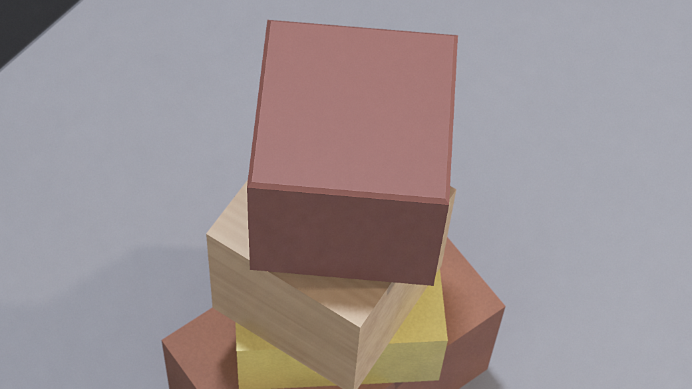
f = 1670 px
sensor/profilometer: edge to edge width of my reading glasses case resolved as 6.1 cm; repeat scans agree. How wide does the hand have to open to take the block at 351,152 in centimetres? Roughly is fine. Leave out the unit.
4

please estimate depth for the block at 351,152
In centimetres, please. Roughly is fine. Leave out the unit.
35

